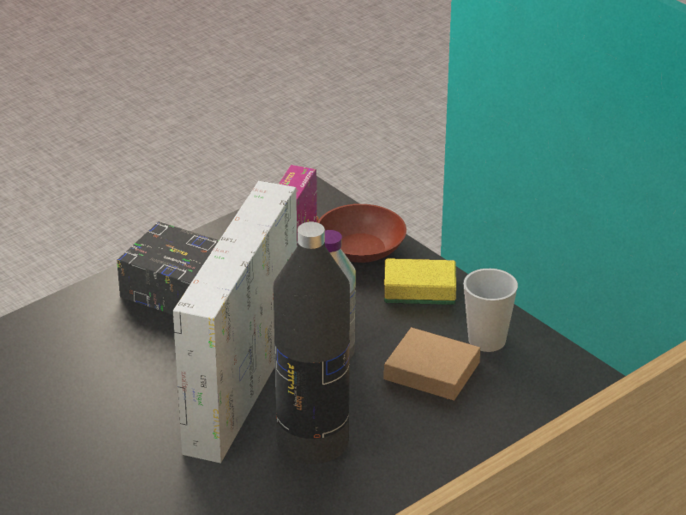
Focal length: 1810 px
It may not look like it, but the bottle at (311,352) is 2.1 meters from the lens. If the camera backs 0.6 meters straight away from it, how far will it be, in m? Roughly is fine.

2.7 meters

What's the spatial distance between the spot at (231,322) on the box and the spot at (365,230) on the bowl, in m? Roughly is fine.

0.5 meters

